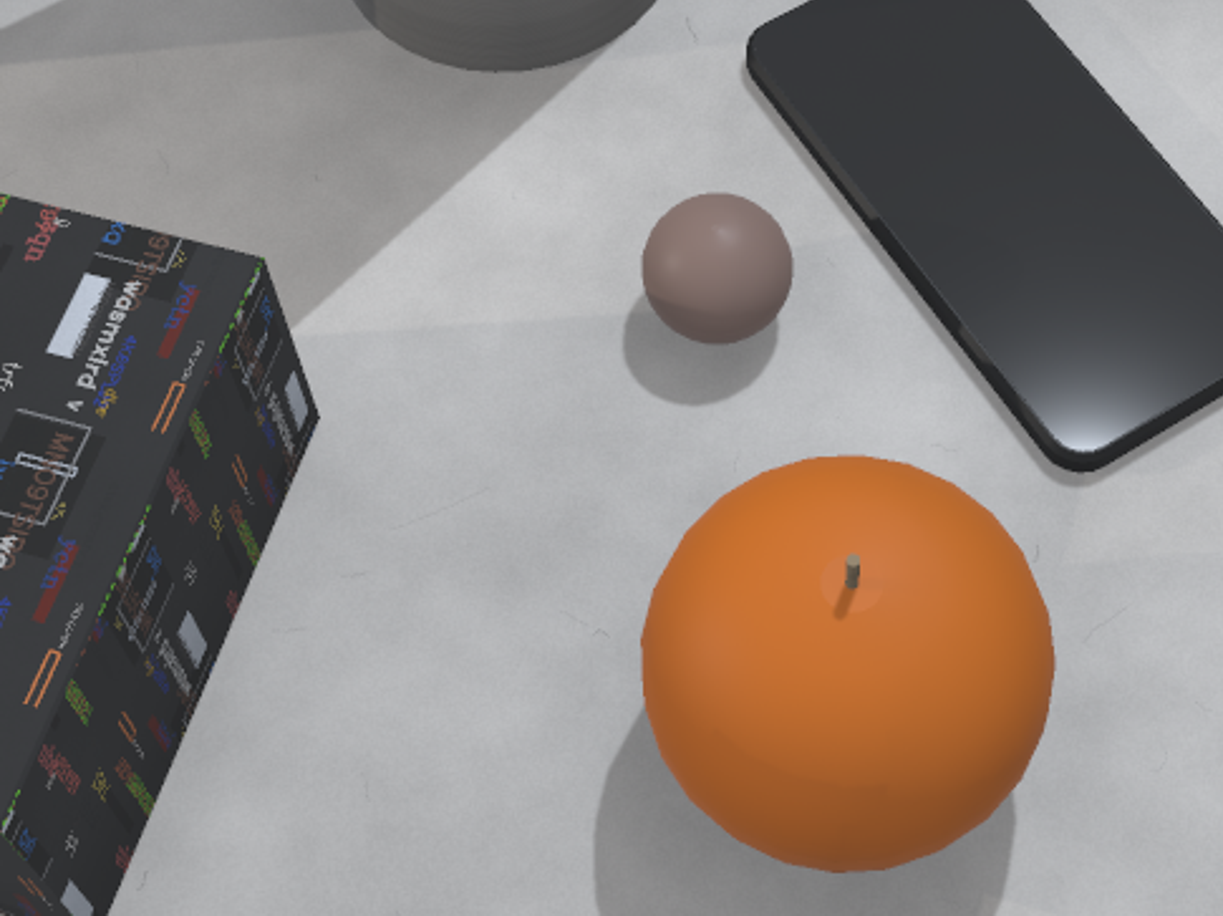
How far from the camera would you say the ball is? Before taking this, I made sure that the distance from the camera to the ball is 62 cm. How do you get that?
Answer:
Depth ≈ 62.0 cm, as given
No estimate is needed, so the answer is 62.0 cm.
